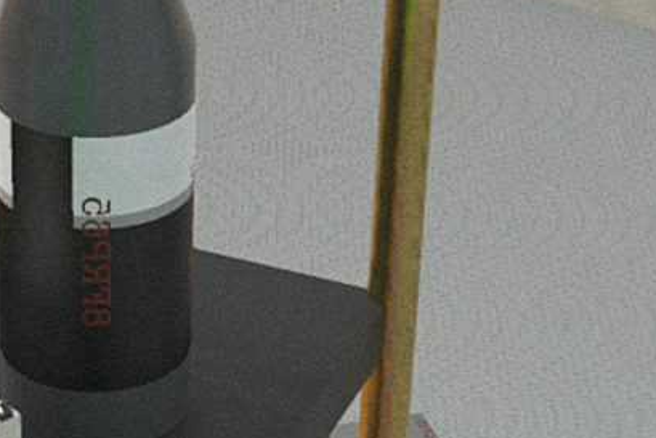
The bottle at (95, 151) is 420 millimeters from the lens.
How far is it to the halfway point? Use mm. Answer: 210 millimeters
